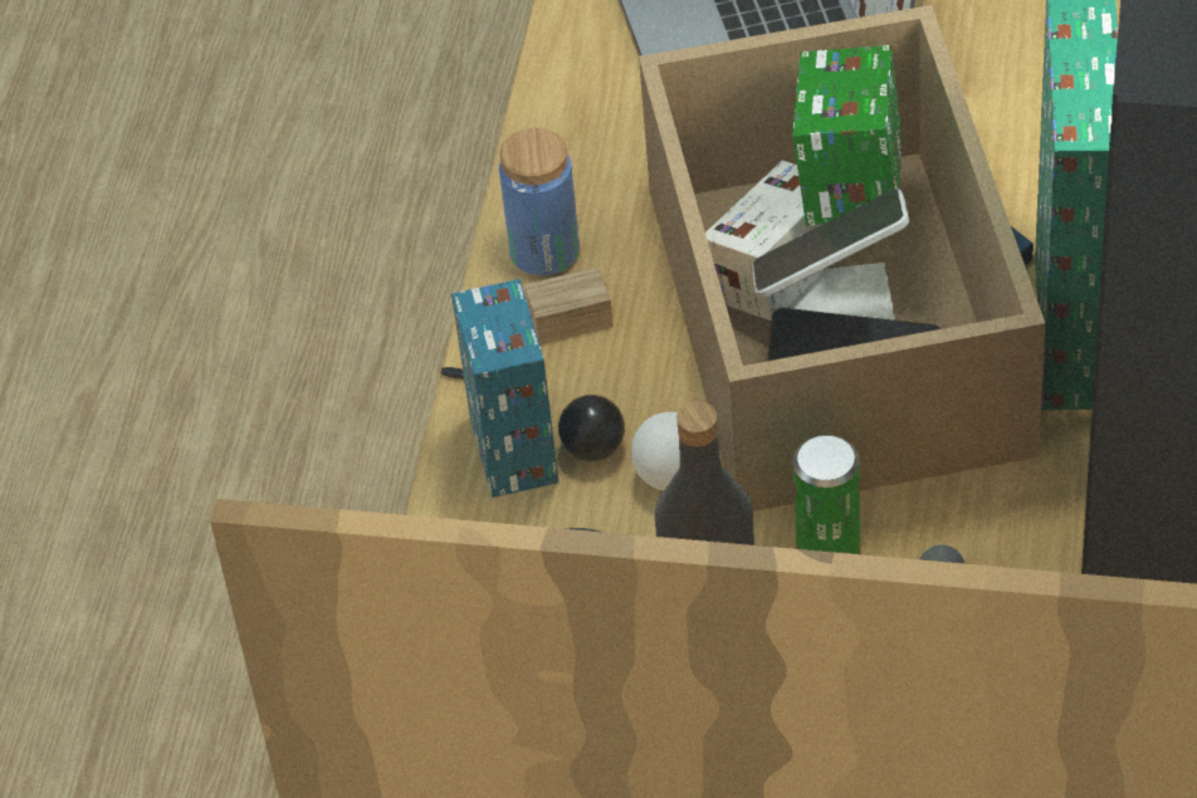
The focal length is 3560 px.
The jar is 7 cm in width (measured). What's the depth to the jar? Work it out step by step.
True span ≈ 7.0 cm (as stated)
Edges: (504, 205), (574, 197)
Span in pixels = sqrt((574 - 504)^2 + (205 - 197)^2) = 70 px
Distance = focal length * true span / span in pixels = 3560 * 7.0 / 70 = 356.0 cm
